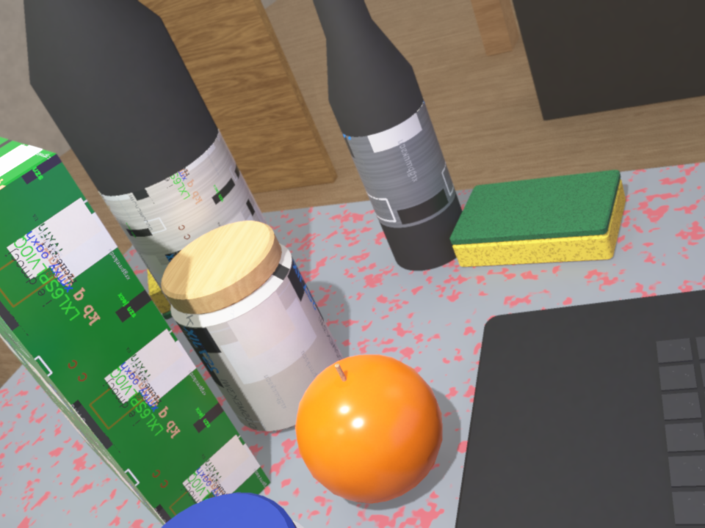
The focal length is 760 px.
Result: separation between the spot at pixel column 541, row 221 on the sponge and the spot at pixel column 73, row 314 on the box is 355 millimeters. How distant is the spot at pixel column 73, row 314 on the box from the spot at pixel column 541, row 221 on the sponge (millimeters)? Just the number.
355
